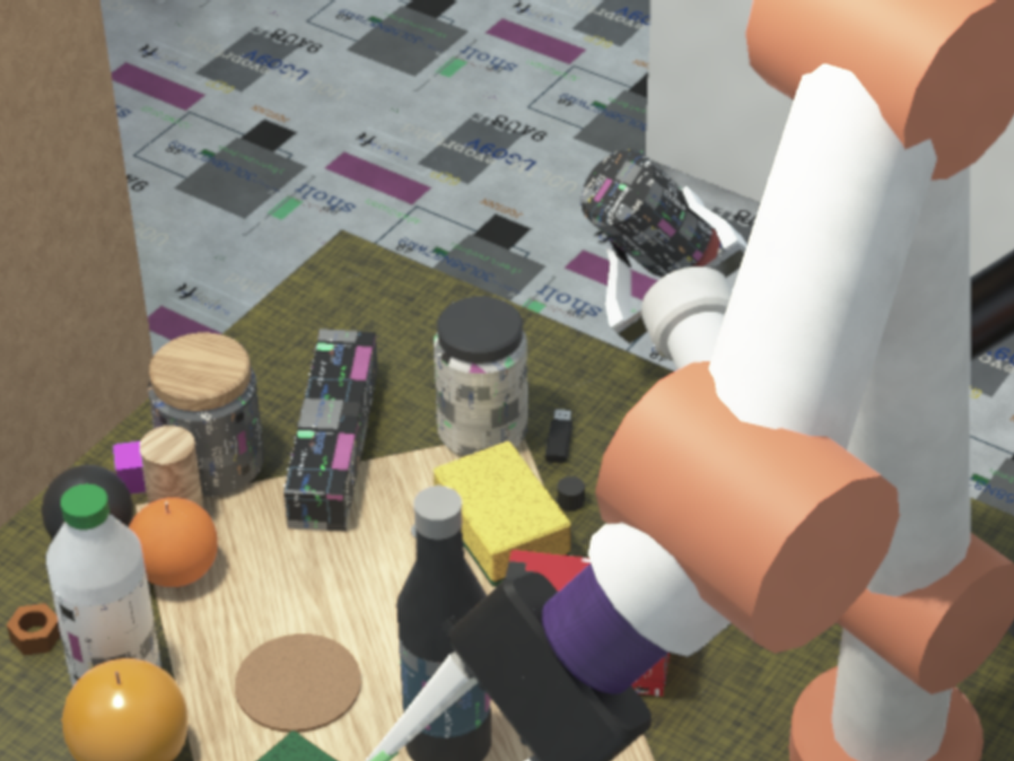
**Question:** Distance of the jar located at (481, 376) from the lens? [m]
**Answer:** 1.8 metres

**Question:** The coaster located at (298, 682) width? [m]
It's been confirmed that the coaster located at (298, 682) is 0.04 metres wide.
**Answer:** 0.04 metres

